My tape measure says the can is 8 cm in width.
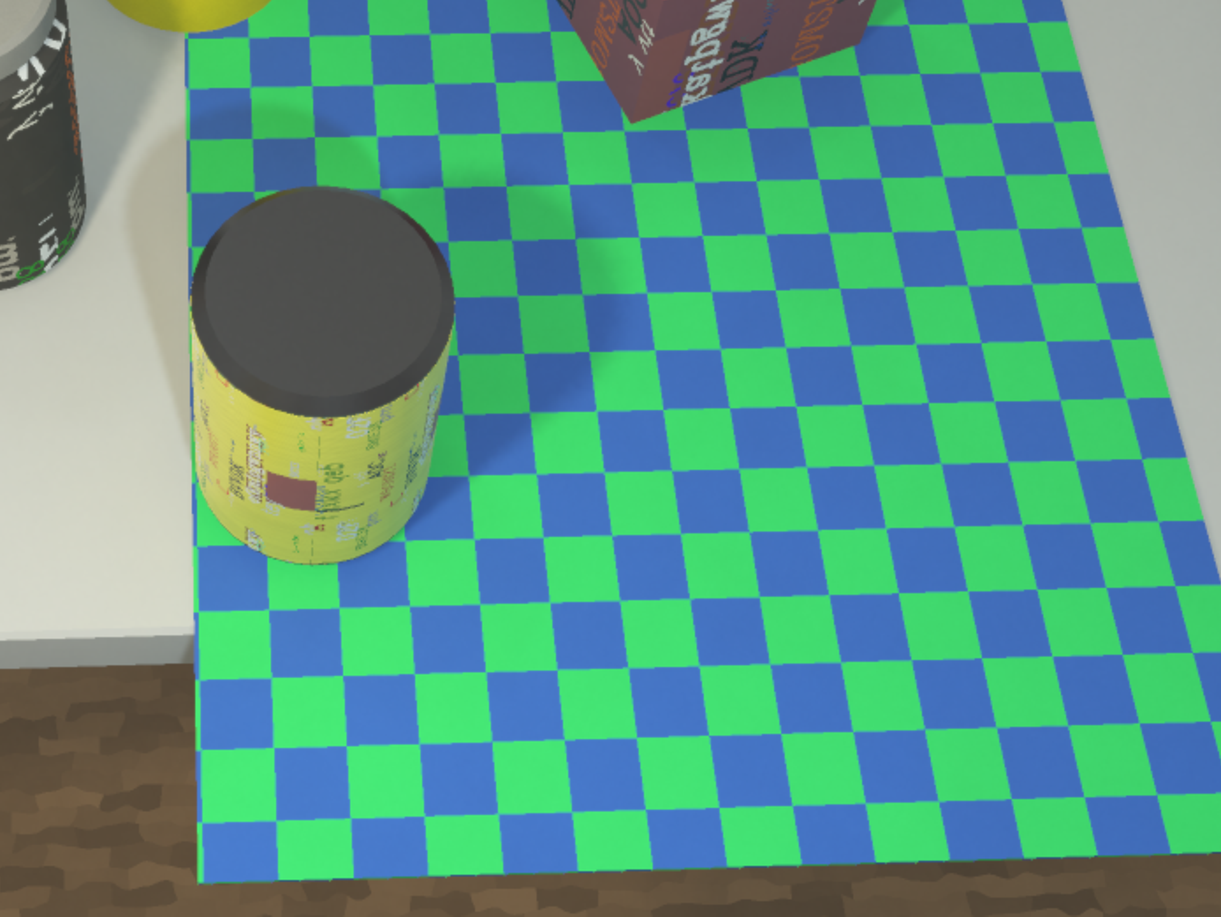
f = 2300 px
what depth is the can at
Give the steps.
Actual size = 8.0 cm (as stated)
Opposite edges: (194, 374), (444, 374)
Apparent size = 444 - 194 = 250 px
Depth = focal length × actual size / apparent size = 2300 × 8.0 / 250 = 73.6 cm
